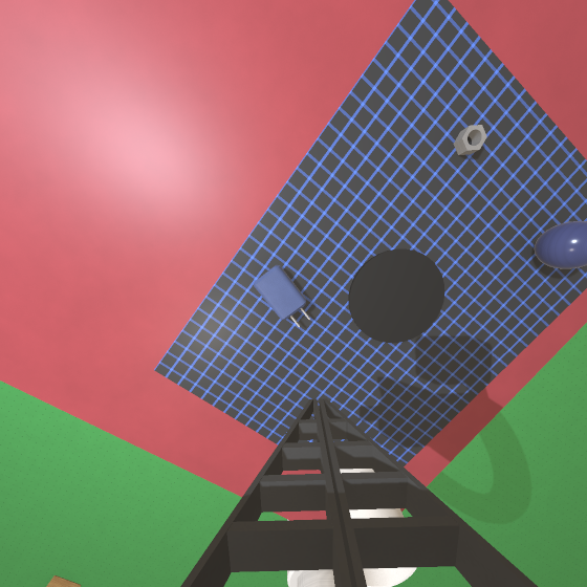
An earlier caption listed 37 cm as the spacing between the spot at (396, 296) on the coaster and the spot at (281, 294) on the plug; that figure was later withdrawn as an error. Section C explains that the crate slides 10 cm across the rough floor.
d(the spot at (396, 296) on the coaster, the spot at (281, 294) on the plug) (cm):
11.9
